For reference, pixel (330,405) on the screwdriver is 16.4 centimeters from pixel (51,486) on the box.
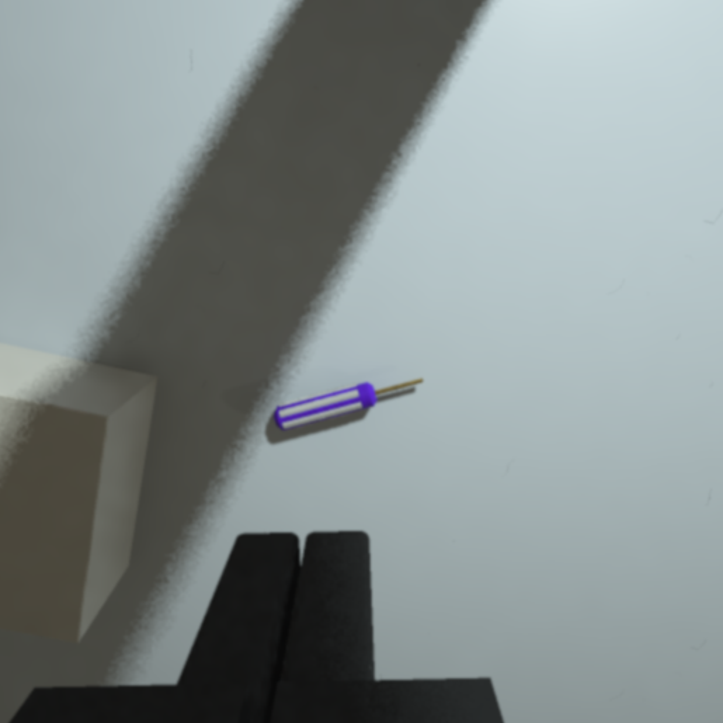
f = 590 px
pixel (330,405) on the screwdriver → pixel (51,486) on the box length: 16.4 centimeters
